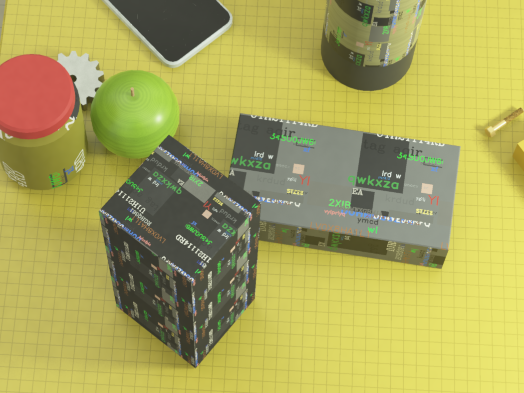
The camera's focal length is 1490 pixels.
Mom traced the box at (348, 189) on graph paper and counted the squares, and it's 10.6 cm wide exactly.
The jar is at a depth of 121.5 cm.
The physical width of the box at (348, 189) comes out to 10.6 cm.
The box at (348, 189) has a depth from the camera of 126.7 cm.
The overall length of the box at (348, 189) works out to 19.2 cm.
